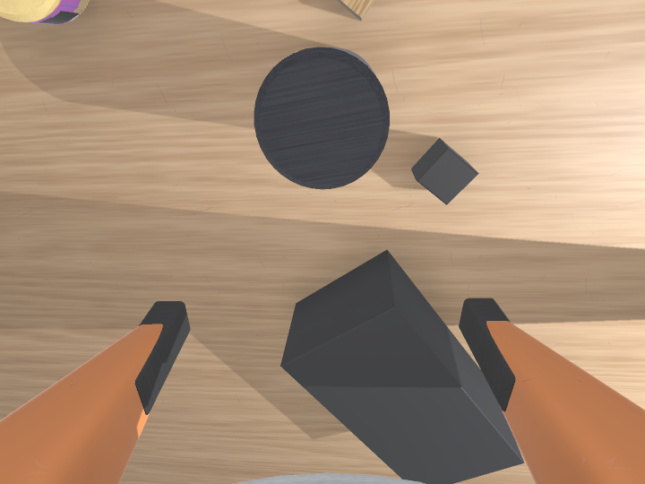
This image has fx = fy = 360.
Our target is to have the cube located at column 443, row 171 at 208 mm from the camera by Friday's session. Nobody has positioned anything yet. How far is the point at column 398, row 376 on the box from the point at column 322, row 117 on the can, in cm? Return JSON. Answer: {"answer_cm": 22}
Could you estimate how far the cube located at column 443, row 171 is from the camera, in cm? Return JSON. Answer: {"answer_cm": 26.3}
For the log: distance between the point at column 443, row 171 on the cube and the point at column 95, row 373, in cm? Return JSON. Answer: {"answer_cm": 24.6}
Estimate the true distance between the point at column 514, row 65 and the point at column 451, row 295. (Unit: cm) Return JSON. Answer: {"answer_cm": 20.5}
